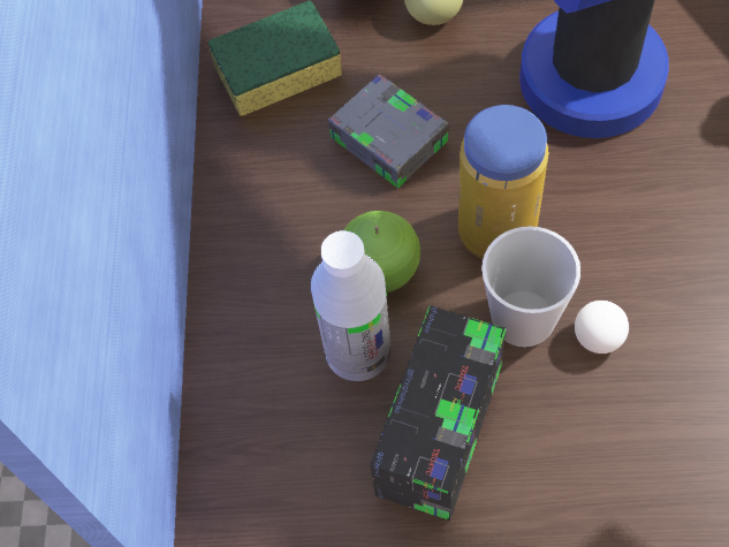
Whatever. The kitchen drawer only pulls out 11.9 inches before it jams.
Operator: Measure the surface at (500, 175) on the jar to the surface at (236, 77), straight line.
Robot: I'd say 11.9 inches.
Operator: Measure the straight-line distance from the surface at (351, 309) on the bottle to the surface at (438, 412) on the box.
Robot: About 3.9 inches apart.
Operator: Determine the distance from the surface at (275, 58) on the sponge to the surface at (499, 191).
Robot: Roughly 11.3 inches.
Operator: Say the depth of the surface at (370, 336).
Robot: About 34.1 inches from the camera.
